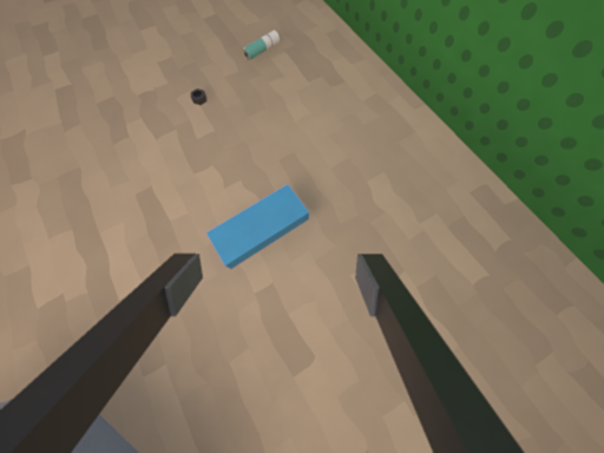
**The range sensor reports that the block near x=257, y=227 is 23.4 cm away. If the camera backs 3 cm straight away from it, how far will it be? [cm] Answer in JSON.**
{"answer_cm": 26.4}

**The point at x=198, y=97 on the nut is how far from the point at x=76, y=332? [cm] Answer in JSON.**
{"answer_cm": 28.5}

